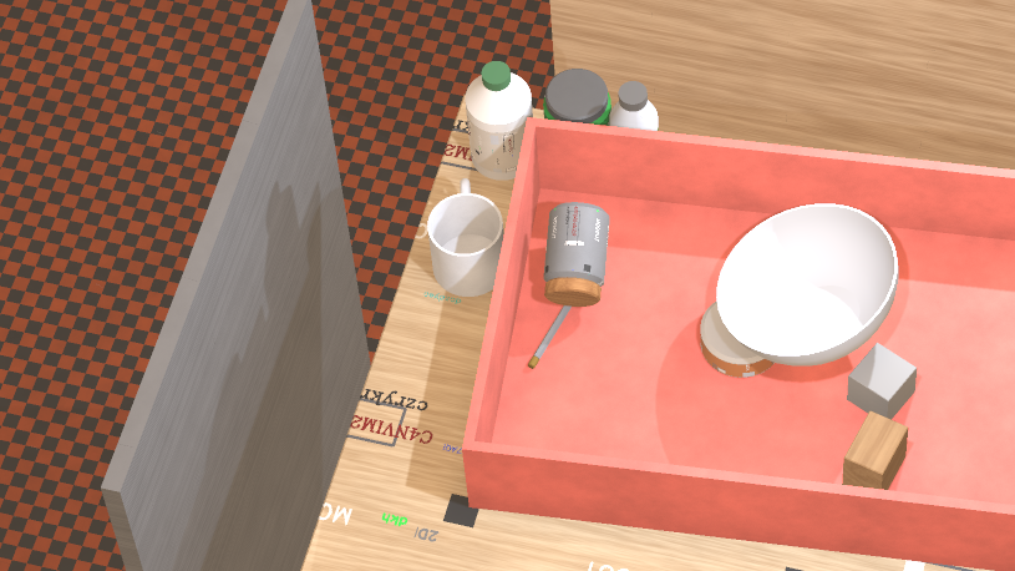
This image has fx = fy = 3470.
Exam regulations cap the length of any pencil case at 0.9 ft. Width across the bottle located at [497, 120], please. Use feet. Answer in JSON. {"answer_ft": 0.2}
